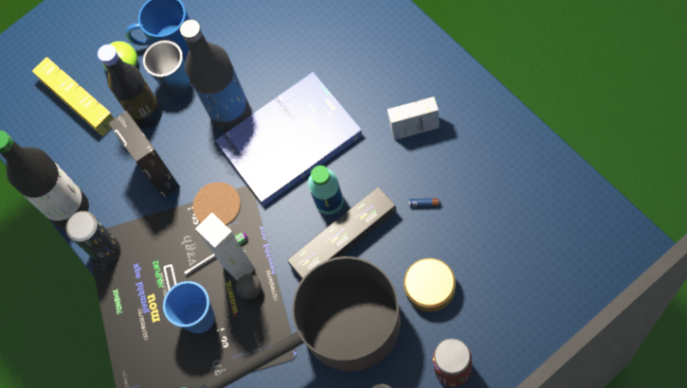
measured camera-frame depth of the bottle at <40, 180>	1.68 meters
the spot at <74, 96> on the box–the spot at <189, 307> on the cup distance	0.46 meters
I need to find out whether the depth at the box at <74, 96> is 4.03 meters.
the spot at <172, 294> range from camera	1.7 meters
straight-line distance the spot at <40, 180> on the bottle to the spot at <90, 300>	1.09 meters
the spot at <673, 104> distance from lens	2.73 meters
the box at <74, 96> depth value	1.9 meters
